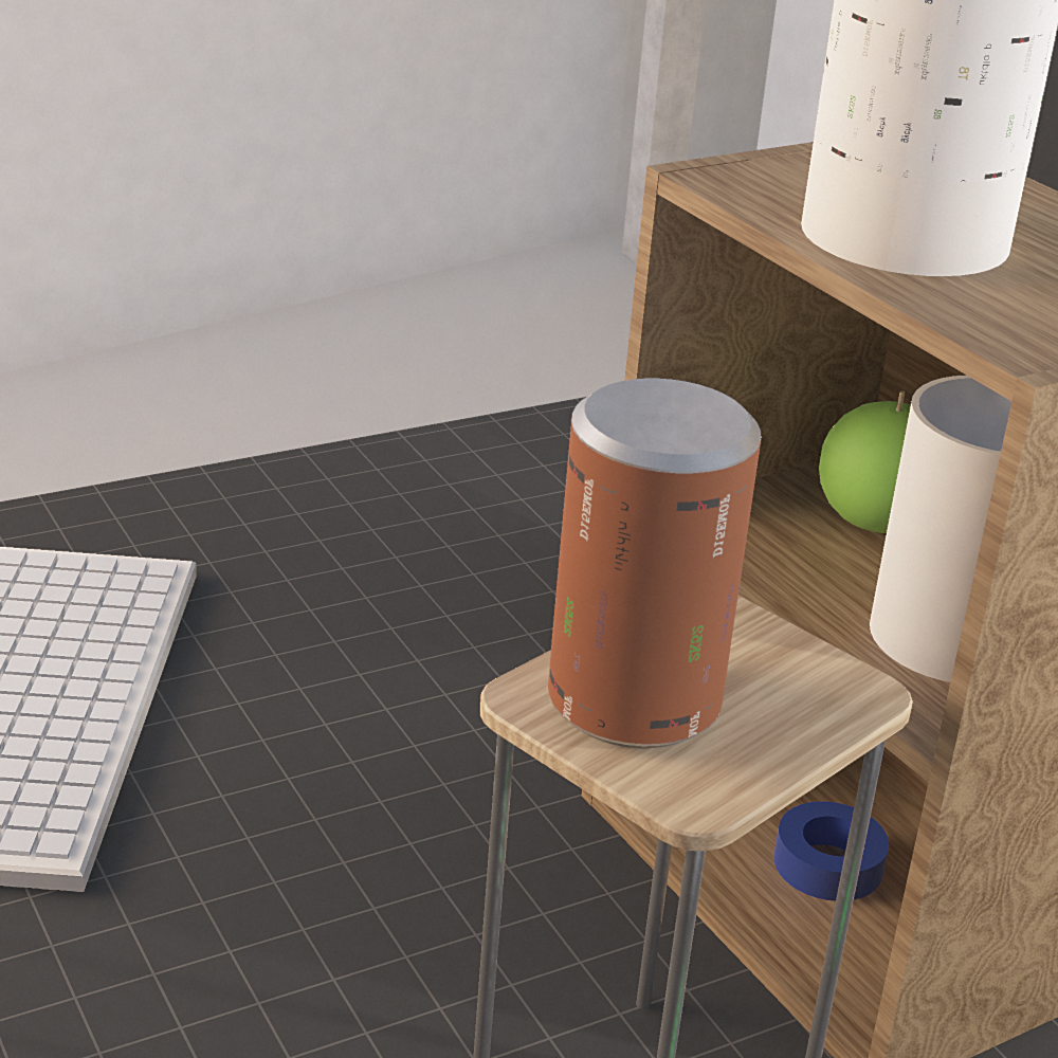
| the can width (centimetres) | 6.4 |
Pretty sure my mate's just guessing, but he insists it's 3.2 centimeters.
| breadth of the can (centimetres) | 6.4 |
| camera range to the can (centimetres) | 64.7 |
